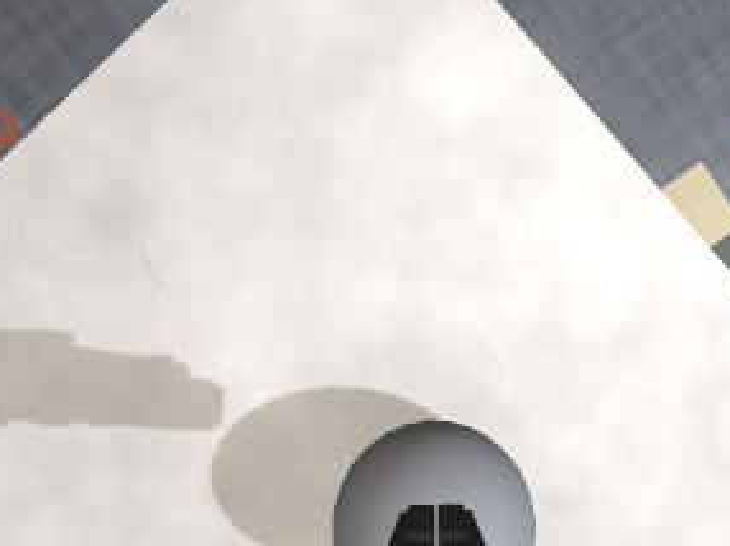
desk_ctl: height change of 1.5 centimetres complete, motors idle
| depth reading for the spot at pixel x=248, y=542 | 25 centimetres. |
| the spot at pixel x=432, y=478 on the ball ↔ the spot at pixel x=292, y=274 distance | 8 centimetres. |
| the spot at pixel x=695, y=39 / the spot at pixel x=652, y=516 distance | 15 centimetres. |
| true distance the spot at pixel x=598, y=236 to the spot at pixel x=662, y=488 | 8 centimetres. |
